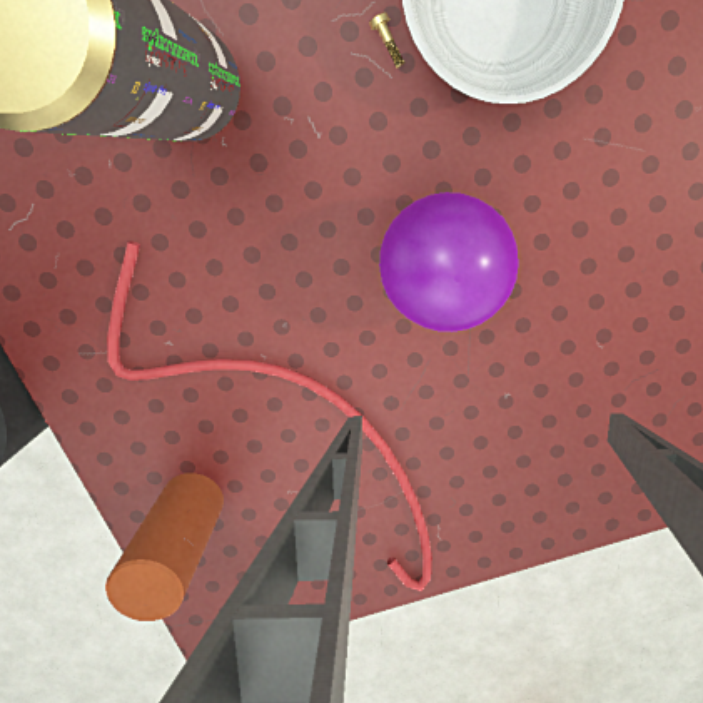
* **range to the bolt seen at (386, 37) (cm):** 23
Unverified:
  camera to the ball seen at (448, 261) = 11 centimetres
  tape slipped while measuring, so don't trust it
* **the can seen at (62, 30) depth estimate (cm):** 13
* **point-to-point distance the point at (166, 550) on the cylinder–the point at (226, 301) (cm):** 12
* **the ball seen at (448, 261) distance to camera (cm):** 21
